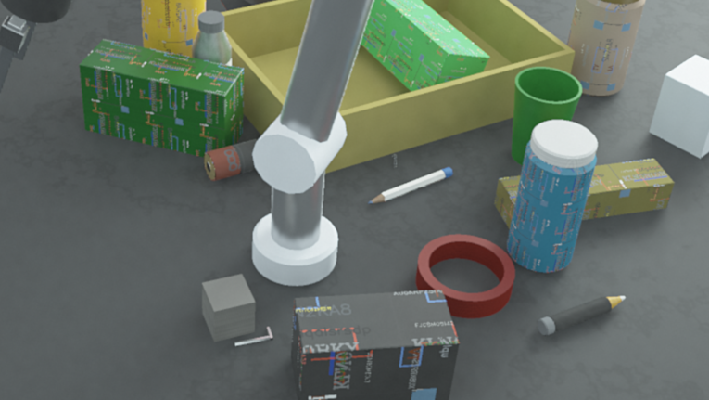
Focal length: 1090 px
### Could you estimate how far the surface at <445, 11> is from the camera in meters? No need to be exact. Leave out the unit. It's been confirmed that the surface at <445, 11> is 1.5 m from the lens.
1.5

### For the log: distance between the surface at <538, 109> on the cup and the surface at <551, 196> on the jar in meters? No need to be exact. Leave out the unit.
0.17

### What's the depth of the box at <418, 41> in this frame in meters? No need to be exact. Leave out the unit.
1.29

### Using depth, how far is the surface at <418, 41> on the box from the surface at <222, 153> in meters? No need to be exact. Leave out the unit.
0.28

